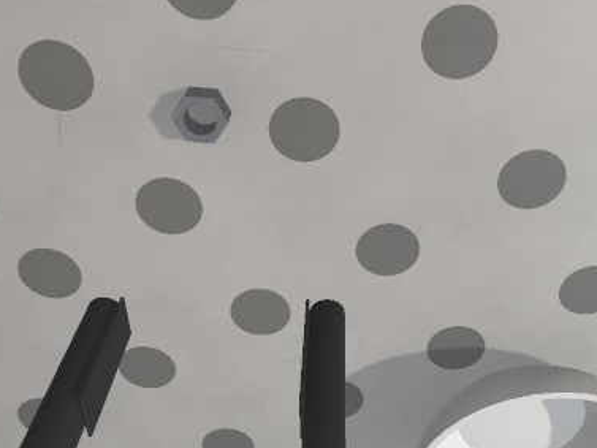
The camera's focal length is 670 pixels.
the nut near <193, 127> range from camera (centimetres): 22.4
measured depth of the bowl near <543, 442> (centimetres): 30.2
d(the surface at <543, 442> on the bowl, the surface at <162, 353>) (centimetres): 17.4
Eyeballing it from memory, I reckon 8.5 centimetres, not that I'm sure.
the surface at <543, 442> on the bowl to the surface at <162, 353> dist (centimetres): 17.4
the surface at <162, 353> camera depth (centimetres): 28.6
